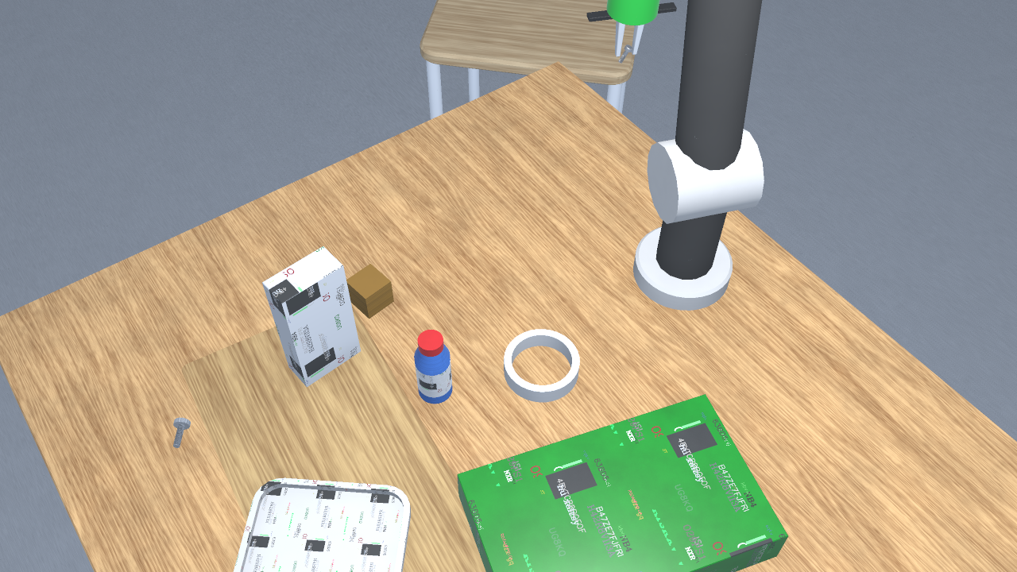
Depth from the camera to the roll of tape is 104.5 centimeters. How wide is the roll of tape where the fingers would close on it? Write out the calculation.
Depth ≈ 104.5 cm (as stated)
Edges: (504, 365), (578, 365)
Apparent span = 578 − 504 = 74 px
Focal length ≈ 920 px
True span = depth × apparent span ÷ focal length = 104.5 × 74 ÷ 920 = 8.4 cm
